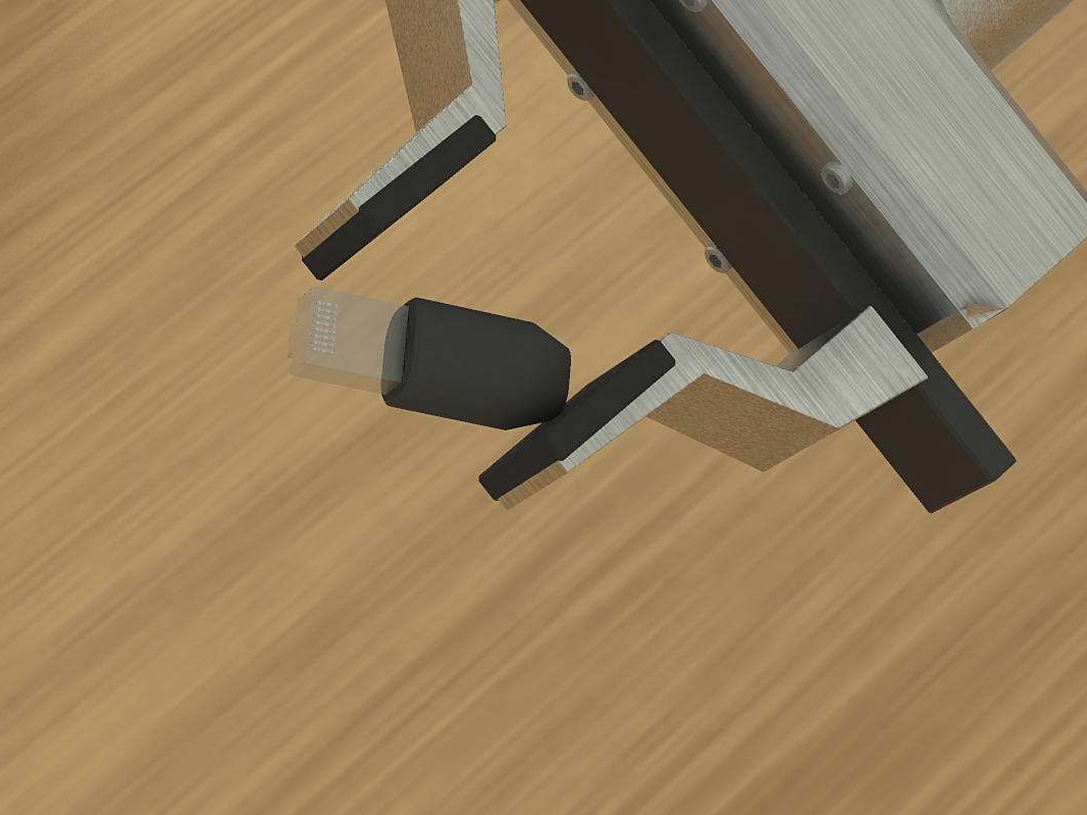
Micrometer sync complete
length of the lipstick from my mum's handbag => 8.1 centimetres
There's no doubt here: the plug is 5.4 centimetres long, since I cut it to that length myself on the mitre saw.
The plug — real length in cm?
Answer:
5.4 centimetres
